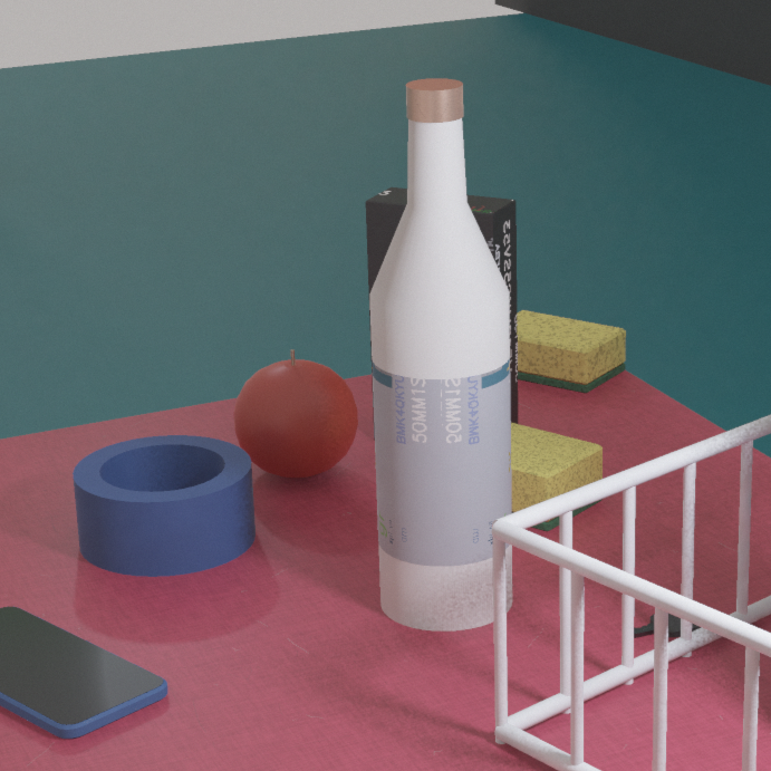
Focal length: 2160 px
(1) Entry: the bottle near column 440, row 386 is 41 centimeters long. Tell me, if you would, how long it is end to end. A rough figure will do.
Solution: That's given as 41 centimeters.
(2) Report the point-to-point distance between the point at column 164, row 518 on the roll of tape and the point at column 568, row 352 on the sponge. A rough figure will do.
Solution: Straight line: 53 centimeters.
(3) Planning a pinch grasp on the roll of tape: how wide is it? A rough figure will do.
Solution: 14 centimeters
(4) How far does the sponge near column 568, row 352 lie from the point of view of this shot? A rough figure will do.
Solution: The depth is 209 centimeters.
